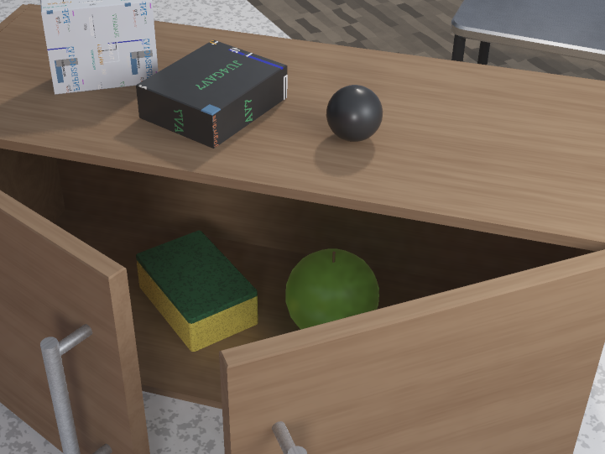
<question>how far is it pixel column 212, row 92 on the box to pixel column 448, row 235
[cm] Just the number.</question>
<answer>30.1</answer>
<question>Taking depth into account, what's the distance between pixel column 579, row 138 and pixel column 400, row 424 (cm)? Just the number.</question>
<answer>25</answer>
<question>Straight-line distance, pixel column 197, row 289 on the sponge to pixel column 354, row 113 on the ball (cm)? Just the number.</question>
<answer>25.8</answer>
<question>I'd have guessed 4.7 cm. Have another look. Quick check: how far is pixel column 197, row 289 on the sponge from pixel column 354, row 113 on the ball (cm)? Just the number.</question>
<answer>25.8</answer>
